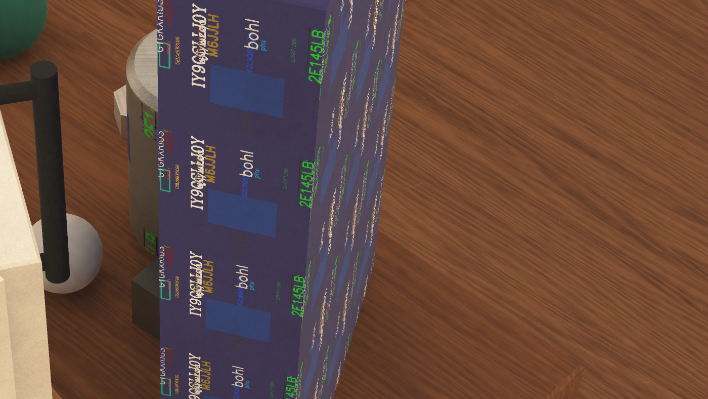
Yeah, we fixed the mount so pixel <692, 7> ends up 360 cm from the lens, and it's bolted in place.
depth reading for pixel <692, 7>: 360 cm
